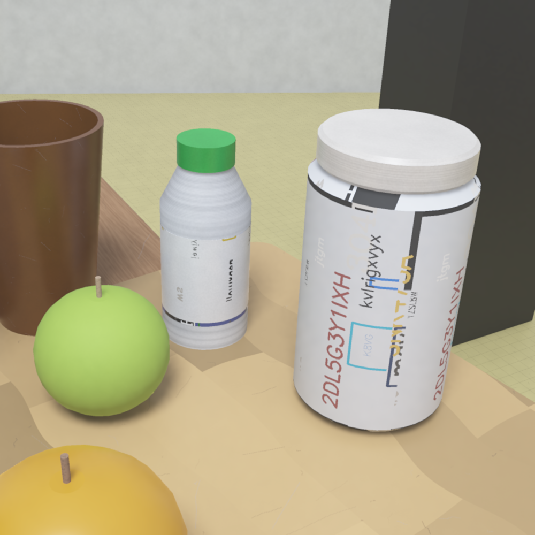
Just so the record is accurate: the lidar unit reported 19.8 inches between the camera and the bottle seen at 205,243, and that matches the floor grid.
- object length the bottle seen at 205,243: 5.9 inches
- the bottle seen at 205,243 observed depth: 19.8 inches
